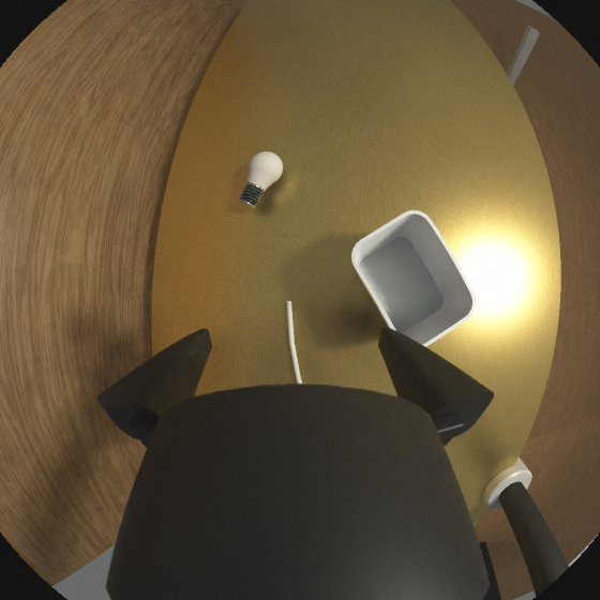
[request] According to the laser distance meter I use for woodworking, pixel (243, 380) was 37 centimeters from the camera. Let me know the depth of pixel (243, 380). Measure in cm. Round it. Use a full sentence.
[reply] Seen from the camera, pixel (243, 380) lies at a depth of 37 centimeters.
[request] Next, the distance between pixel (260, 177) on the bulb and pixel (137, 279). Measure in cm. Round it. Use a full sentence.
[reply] The straight-line distance between pixel (260, 177) on the bulb and pixel (137, 279) is 49 centimeters.
